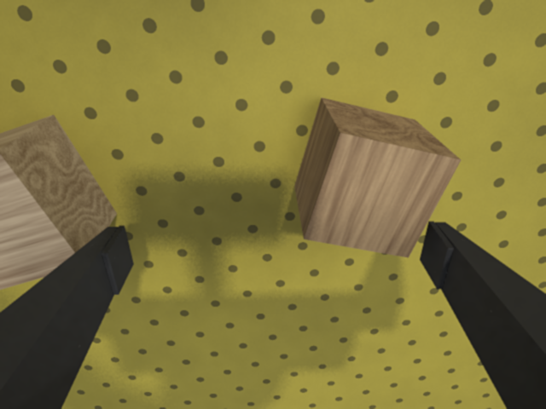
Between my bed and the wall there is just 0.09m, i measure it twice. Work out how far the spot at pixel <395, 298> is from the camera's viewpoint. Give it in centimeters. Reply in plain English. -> About 19.7 cm.
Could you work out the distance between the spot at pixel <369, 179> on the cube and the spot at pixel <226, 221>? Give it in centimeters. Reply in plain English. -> They're about 7.5 cm apart.
